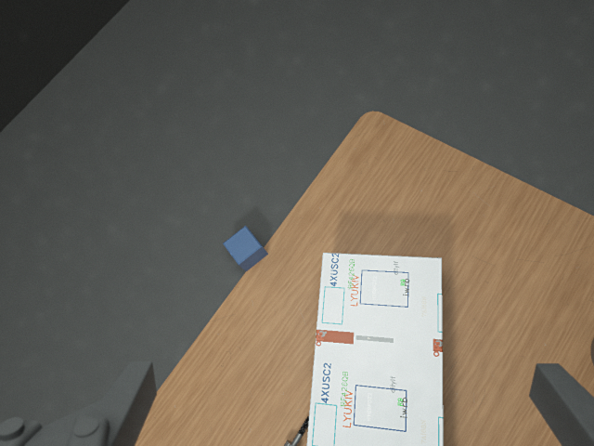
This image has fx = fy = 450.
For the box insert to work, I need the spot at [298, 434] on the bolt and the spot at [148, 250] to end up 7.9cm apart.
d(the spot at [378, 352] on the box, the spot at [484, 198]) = 19.9cm.
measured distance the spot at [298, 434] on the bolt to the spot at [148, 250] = 25.2cm.
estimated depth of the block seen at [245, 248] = 44.7cm.
